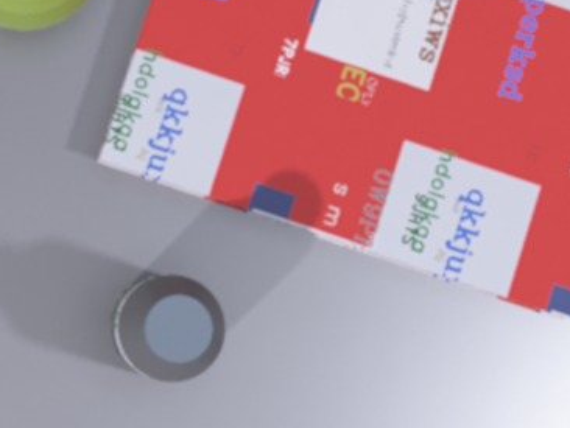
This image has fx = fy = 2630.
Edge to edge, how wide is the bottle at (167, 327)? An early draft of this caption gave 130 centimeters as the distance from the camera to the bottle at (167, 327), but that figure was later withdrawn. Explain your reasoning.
Distance from the camera ~ 121.6 cm
Edge pixels: (109, 329), (225, 329)
Size in the image = 225 - 109 = 116 px
Physical size = distance from the camera * size in the image / focal length = 121.6 * 116 / 2630 = 5.4 cm
